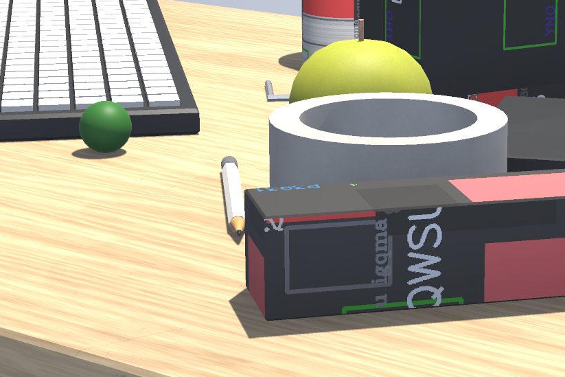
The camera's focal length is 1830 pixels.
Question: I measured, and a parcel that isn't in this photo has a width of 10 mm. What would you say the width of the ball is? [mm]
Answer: 26 mm, roughly.

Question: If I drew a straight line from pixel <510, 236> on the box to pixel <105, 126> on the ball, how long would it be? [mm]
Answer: That's roughly 290 mm.

